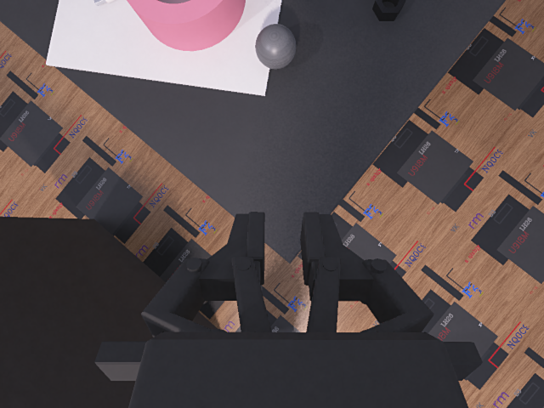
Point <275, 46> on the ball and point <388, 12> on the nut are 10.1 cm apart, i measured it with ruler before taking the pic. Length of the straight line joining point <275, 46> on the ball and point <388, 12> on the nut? 10.1 cm
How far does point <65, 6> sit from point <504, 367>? 104.7 cm
